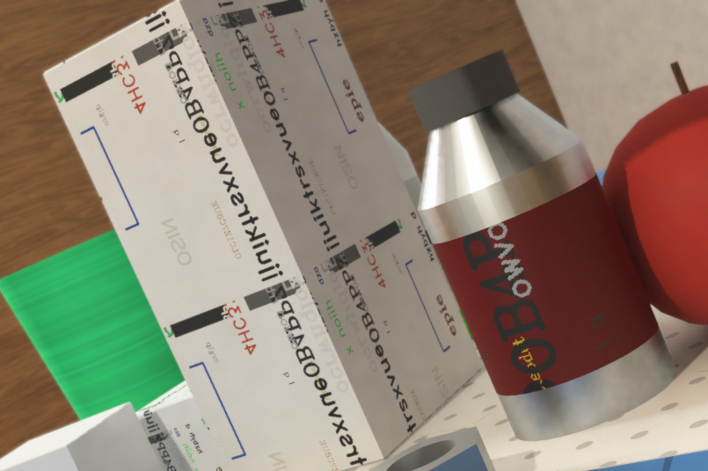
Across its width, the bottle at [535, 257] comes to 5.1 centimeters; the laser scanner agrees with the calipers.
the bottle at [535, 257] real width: 5.1 centimeters
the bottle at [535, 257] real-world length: 10.8 centimeters
